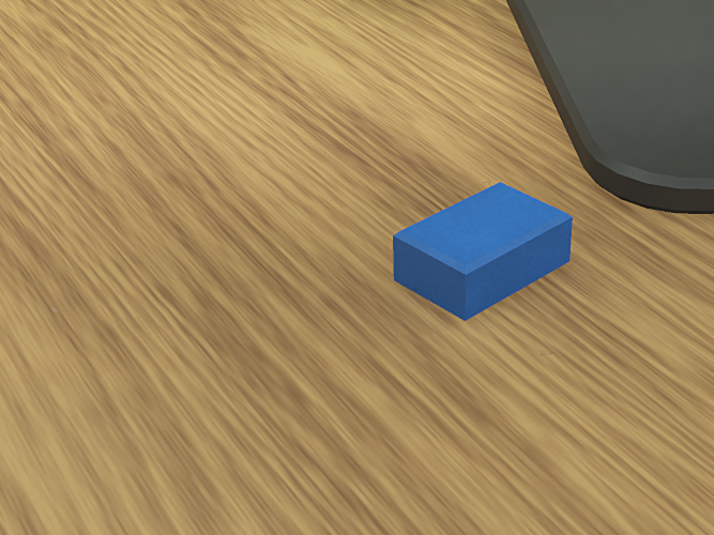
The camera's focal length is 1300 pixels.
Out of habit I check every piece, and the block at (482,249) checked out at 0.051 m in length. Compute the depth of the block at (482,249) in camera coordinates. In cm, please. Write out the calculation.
Real size ≈ 5.1 cm, as given
Opposite edges: (408, 288), (562, 211)
Size in pixels = √((562 − 408)² + (288 − 211)²) = 172 px
Distance = focal length × real size / size in pixels = 1300 × 5.1 / 172 = 38.5 cm
